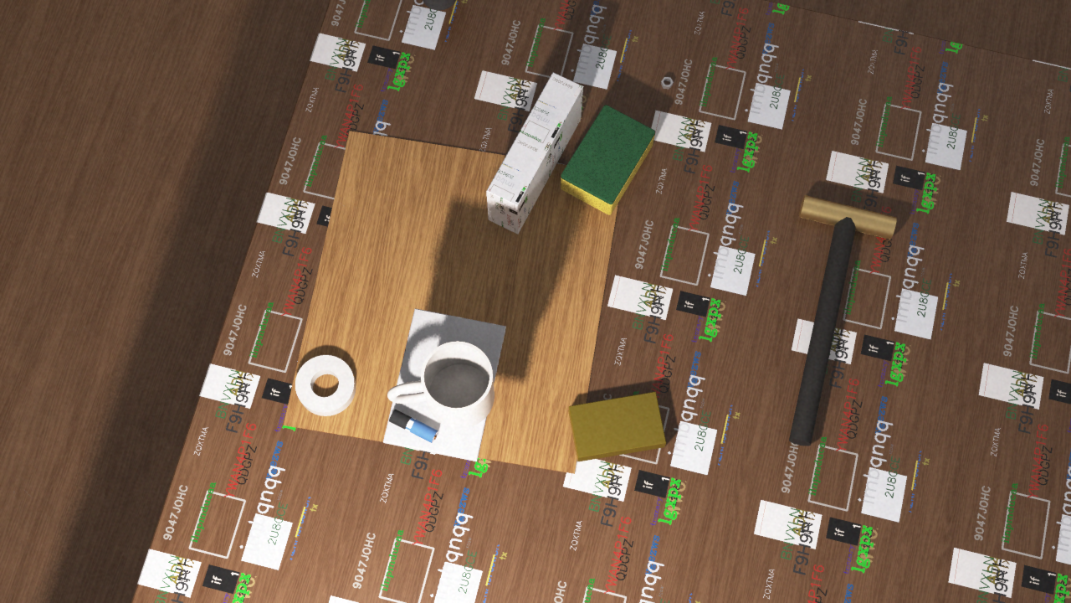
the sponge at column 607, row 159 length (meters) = 0.11
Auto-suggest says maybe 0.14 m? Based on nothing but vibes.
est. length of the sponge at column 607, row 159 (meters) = 0.11
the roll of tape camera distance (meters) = 1.64
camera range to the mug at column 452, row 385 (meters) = 1.49
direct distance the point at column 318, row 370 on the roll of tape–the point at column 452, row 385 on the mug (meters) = 0.22
